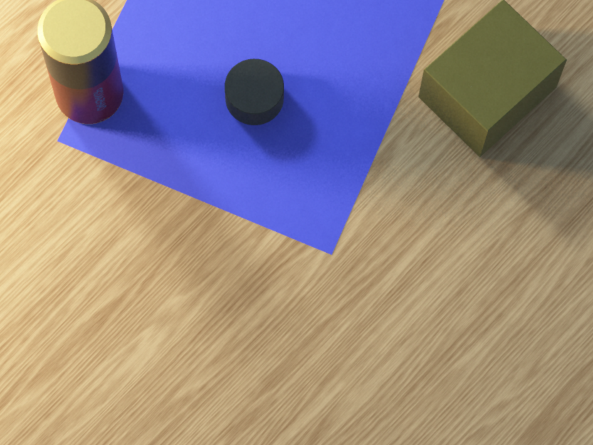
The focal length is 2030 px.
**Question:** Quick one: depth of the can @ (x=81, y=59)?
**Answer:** 145 cm

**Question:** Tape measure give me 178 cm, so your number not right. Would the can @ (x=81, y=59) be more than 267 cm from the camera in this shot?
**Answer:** no

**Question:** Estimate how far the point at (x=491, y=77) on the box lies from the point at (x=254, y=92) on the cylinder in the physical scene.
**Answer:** 22 cm

